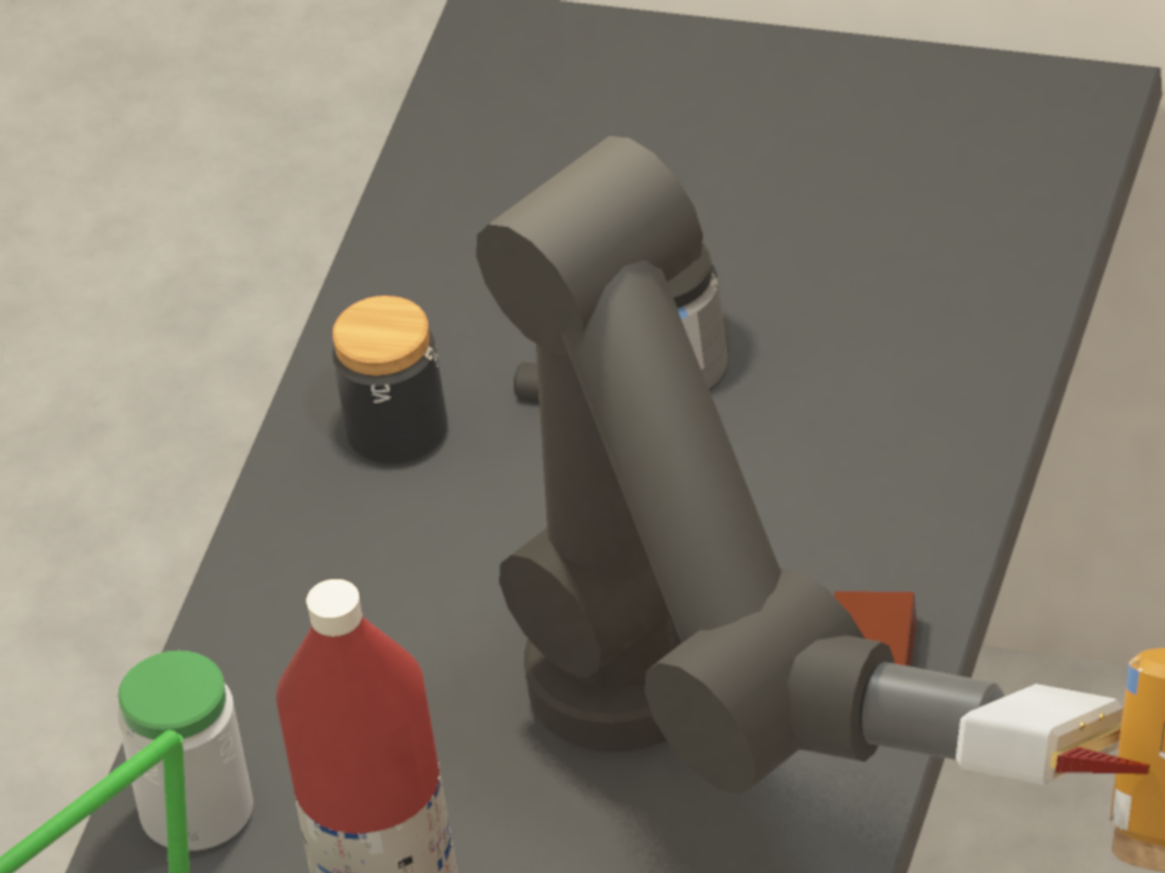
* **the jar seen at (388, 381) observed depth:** 14.5ft
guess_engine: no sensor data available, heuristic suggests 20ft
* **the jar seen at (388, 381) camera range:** 14.5ft
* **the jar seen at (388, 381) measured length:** 0.4ft
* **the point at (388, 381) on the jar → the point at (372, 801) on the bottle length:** 1.5ft
